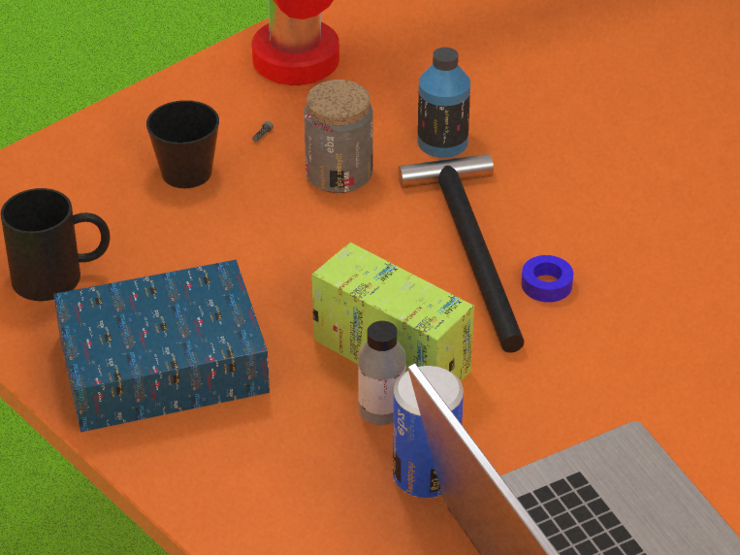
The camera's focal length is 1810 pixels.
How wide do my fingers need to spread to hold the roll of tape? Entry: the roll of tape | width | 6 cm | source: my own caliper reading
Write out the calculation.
Physical size = 6.0 cm (from the question)
Answer: 6.0 cm
